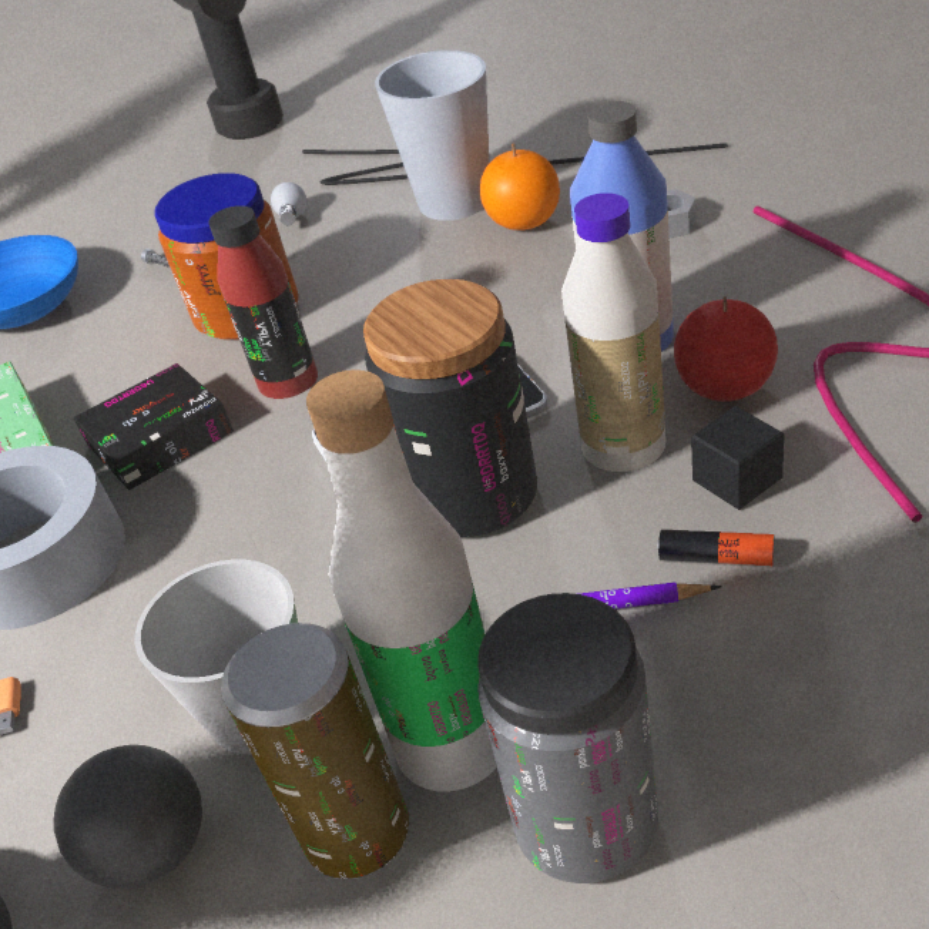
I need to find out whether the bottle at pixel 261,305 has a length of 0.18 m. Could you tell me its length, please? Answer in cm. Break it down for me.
Depth ≈ 78.2 cm
Edges: (229, 208), (291, 396)
Apparent size = √((291 - 229)² + (396 - 208)²) = 198 px
Focal length ≈ 1140 px
Real size = depth × apparent size / focal length = 78.2 × 198 / 1140 = 13.6 cm
